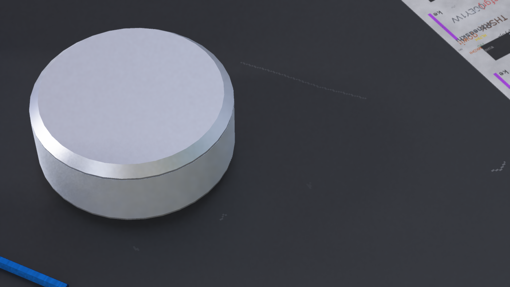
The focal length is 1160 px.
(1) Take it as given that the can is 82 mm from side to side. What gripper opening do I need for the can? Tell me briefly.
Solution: 82 mm, going by the figure you gave.
